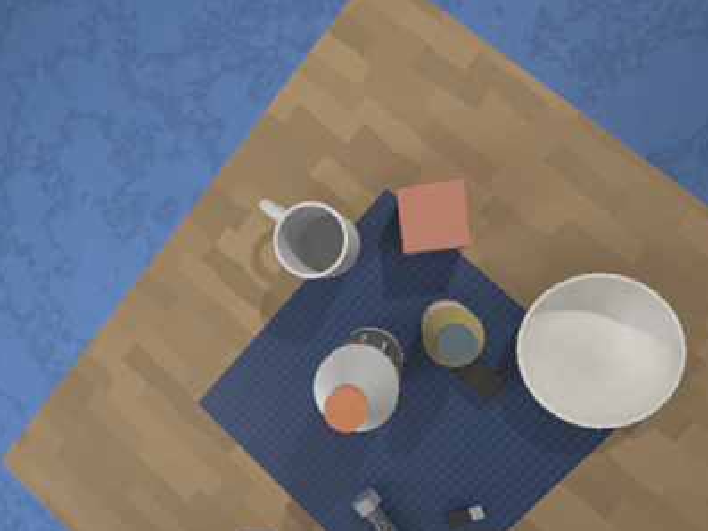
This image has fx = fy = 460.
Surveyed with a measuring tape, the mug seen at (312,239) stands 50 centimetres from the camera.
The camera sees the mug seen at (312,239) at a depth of 50 centimetres.
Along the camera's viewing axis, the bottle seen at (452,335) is 35.2 centimetres out.
